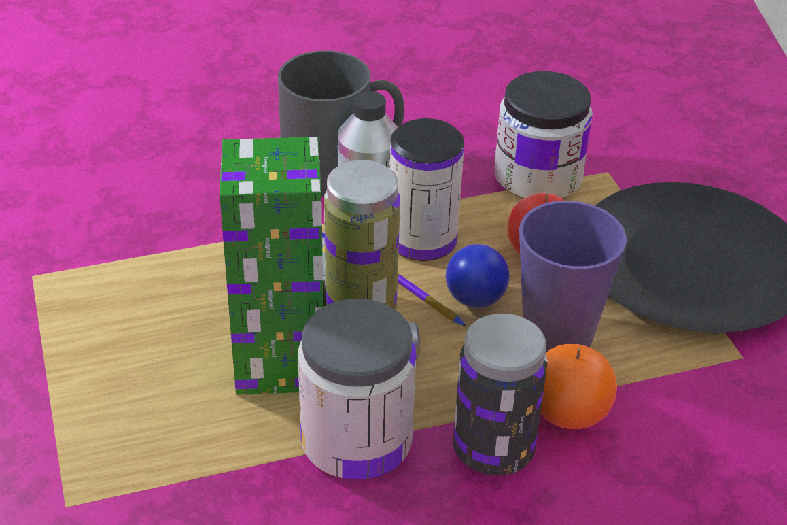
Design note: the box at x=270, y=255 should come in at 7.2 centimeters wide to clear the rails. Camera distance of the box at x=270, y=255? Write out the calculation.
Actual size: about 7.4 cm
Opposite edges: (225, 267), (322, 264)
Apparent size = sqrt((322 - 225)^2 + (267 - 264)^2) = 97 px
Focal length: about 1280 px
Depth = focal length * actual size / apparent size = 1280 * 7.4 / 97 = 97.6 cm
